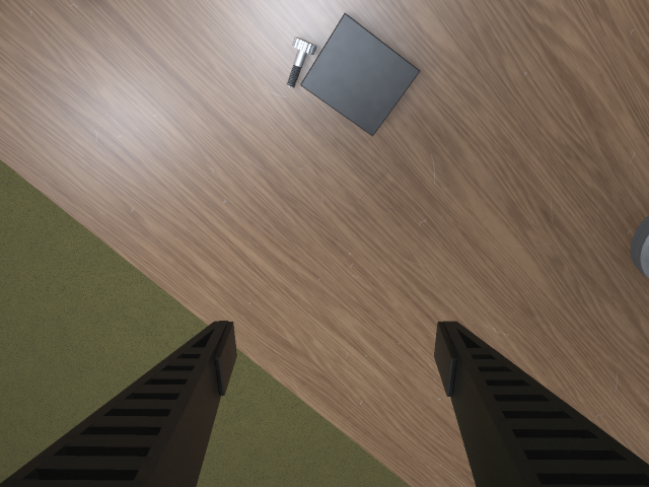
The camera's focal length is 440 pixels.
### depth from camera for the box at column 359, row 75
~351 mm

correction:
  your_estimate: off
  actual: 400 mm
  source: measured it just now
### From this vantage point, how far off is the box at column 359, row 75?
400 mm

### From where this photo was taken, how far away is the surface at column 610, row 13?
~398 mm

